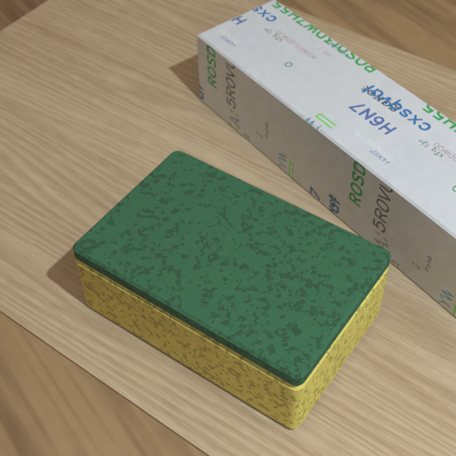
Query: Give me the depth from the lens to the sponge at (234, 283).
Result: 26.7 cm.
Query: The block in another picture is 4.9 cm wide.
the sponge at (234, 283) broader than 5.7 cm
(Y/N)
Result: Y.
